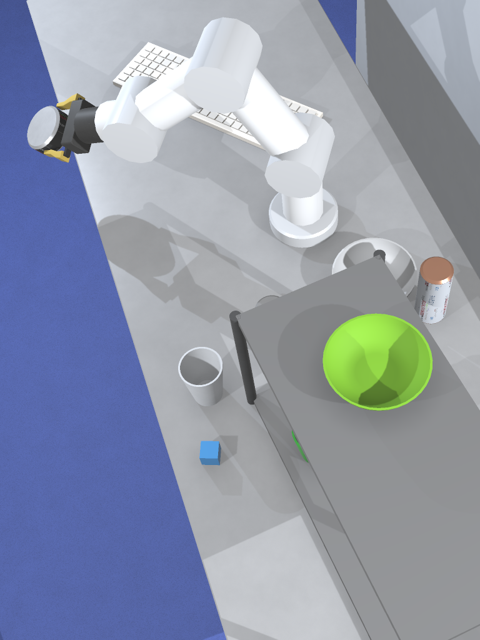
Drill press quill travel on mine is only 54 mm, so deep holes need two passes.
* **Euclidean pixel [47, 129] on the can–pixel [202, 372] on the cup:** 528 mm
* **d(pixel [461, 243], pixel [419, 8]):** 576 mm
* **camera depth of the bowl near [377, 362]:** 1165 mm
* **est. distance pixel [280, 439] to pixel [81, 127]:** 629 mm
